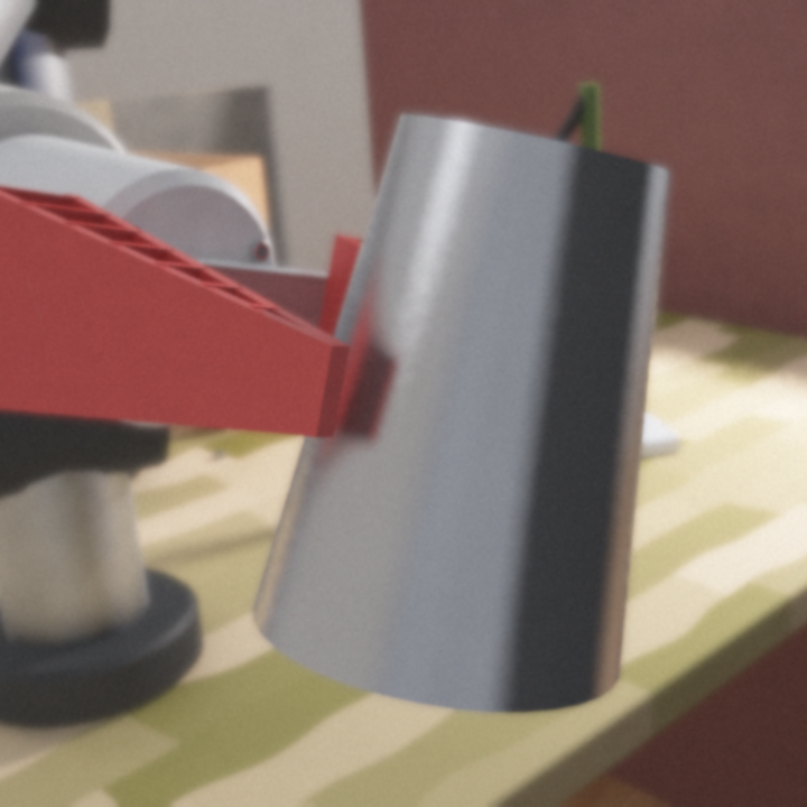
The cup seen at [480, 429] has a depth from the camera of 7.6 in.
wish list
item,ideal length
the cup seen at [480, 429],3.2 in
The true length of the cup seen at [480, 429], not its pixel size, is 3.5 in.
